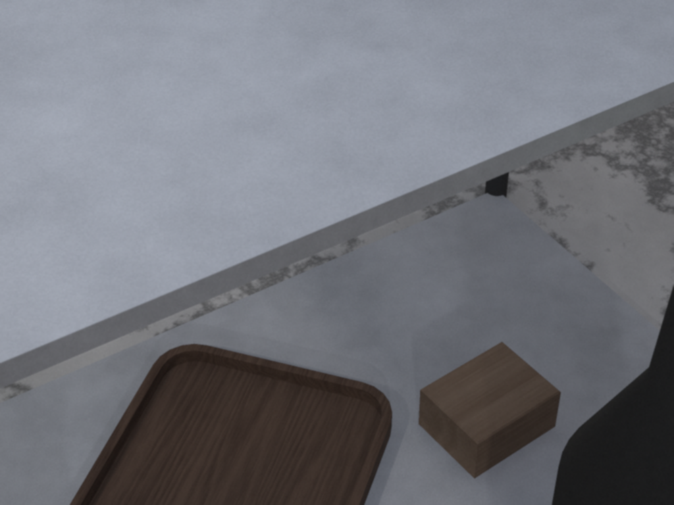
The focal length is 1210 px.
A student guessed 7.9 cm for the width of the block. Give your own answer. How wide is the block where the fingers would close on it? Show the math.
Distance ≈ 64.9 cm
Opposite edges: (436, 441), (540, 374)
Size in pixels = √((540 − 436)² + (441 − 374)²) = 124 px
Physical size = distance × size in pixels / focal length = 64.9 × 124 / 1210 = 6.7 cm
